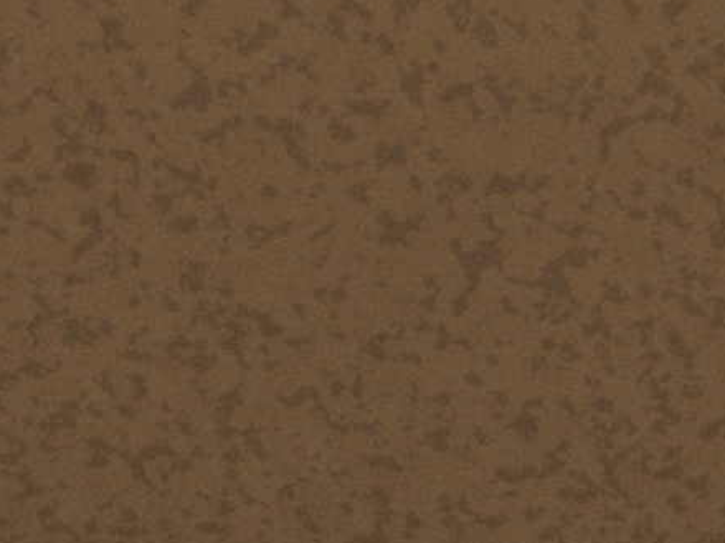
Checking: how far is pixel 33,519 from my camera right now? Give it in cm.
Approx. 20.8 centimetres

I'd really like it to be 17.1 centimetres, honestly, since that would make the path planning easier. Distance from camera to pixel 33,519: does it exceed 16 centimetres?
Yes

